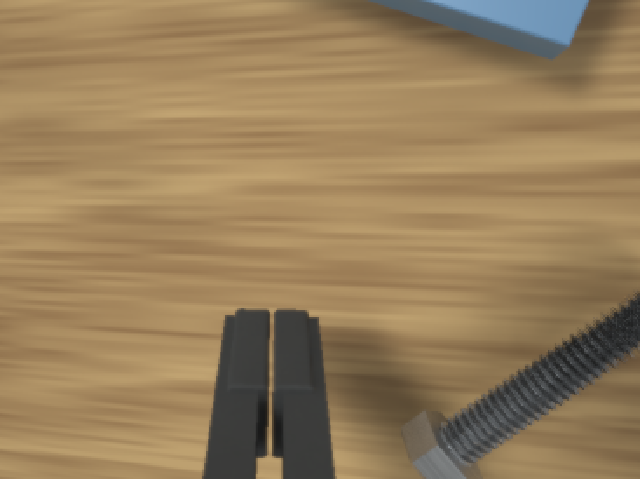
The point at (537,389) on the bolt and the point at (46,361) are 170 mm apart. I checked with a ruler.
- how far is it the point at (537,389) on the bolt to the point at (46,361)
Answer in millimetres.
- 170 mm.
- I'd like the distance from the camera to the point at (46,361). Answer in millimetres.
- Approximately 236 mm.
